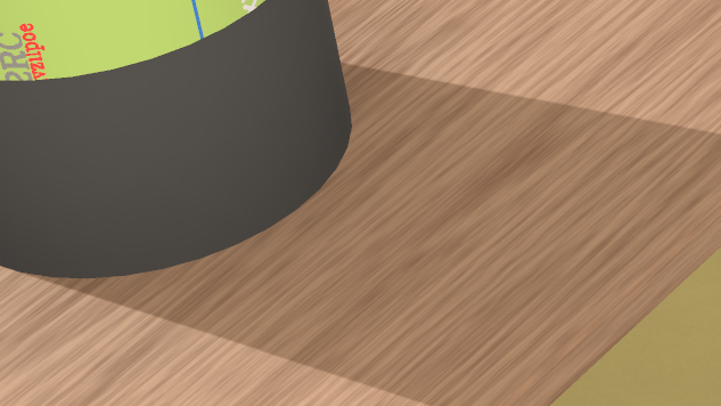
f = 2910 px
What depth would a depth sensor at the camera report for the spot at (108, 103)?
It's roughly 18.7 in from the lens.

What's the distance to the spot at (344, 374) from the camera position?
Around 18.1 in.

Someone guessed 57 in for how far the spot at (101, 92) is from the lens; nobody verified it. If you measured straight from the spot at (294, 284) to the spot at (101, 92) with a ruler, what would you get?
It comes to 1.8 in.

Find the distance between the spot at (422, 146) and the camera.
20.1 in.

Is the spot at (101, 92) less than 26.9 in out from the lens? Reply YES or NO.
YES

